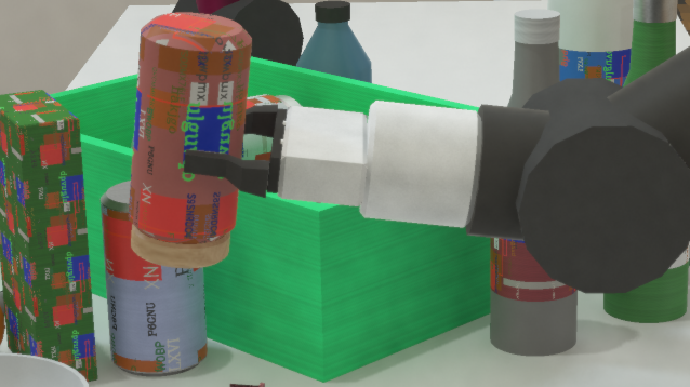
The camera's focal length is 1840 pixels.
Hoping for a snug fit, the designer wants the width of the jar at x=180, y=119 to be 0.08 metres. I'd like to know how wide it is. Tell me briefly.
0.061 metres wide.
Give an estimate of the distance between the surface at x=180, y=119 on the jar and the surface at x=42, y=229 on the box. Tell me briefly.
Straight line: 0.208 metres.
